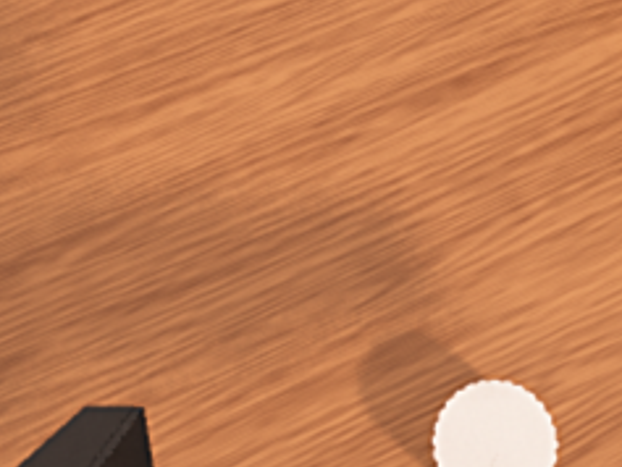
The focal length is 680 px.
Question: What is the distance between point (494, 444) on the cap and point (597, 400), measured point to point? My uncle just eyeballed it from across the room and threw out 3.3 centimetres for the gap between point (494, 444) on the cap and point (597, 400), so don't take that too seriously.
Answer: Around 3.8 centimetres.

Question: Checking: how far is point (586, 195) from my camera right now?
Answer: 18.1 centimetres or so.

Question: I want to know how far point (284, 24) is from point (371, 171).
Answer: Looks like 6.3 centimetres.

